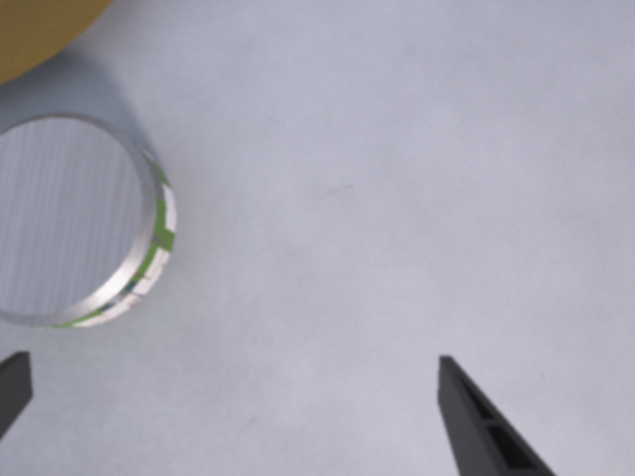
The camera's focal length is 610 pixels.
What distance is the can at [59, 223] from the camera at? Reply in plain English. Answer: The z-distance from the camera to the can at [59, 223] is 232 mm.
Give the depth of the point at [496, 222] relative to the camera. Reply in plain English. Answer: The range from the camera to the point at [496, 222] is 256 mm.
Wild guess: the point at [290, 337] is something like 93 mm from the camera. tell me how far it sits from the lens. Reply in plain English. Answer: The distance between the lens and the point at [290, 337] is 254 mm.
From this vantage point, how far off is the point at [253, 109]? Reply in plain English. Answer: The distance between the lens and the point at [253, 109] is 271 mm.
